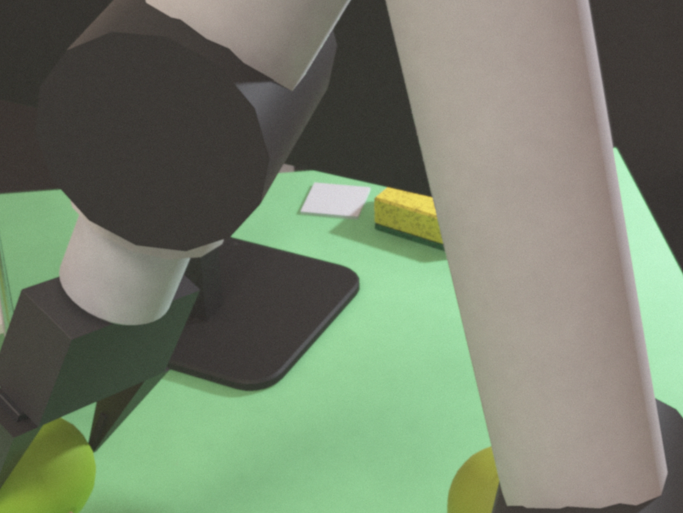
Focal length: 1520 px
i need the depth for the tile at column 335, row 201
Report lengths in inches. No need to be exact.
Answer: 52 inches.
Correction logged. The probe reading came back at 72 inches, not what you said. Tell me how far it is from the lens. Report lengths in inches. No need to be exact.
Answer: 72 inches.
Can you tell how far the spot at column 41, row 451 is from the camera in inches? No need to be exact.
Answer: 45 inches.
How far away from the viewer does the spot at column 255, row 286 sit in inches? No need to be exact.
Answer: 65 inches.
